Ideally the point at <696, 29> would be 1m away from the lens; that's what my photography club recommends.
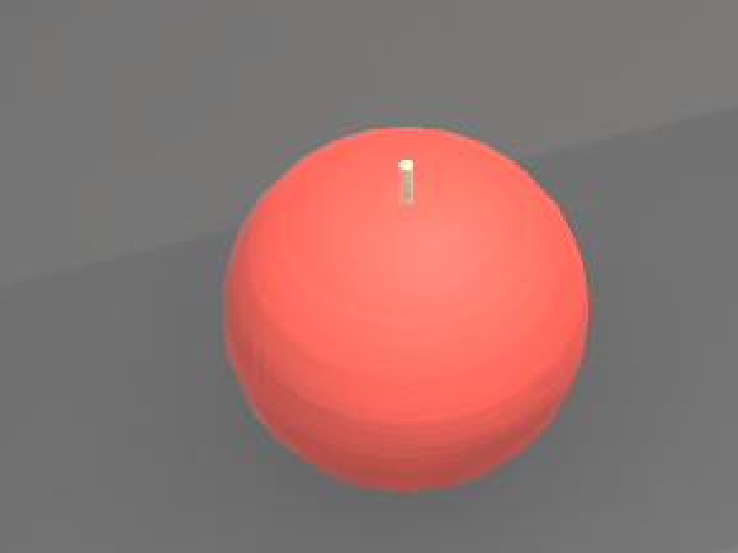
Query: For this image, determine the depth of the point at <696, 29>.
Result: Its depth is about 1.35m.
